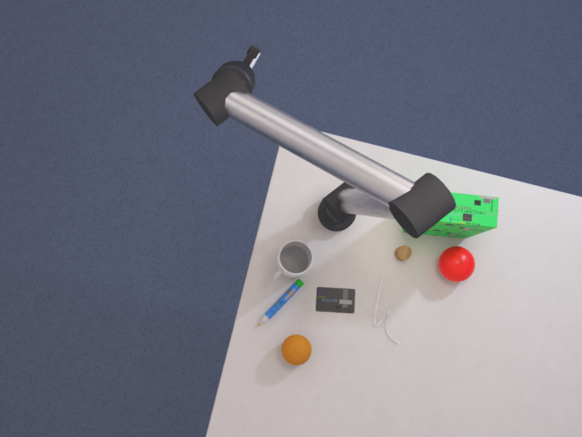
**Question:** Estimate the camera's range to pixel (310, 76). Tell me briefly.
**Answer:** Along the camera's viewing axis, pixel (310, 76) is 253.7 cm out.

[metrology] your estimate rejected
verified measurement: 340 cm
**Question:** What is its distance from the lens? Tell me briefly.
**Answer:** The distance from the camera to pixel (310, 76) is 340 cm.

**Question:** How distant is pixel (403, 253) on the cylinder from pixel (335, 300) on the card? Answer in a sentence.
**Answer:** The Euclidean distance from pixel (335, 300) on the card to pixel (403, 253) on the cylinder measures 24.4 cm.

